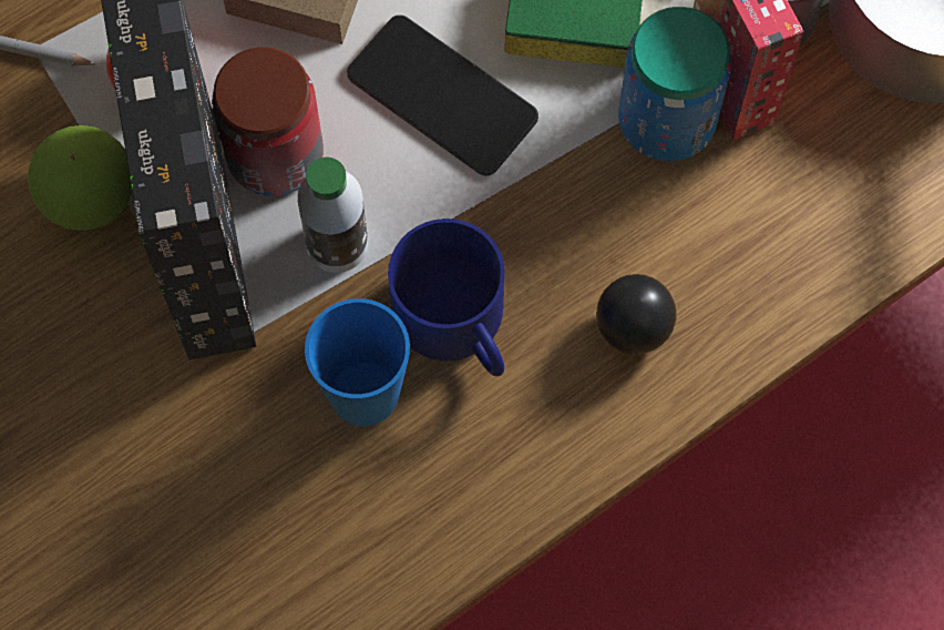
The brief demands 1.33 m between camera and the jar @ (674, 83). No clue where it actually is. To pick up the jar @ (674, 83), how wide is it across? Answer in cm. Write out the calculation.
Depth ≈ 170.2 cm
Endpoints: (624, 76), (724, 91)
Size in the image = √((724 - 624)² + (91 - 76)²) = 101 px
Focal length ≈ 2170 px
True size = depth × size in the image / focal length = 170.2 × 101 / 2170 = 7.9 cm
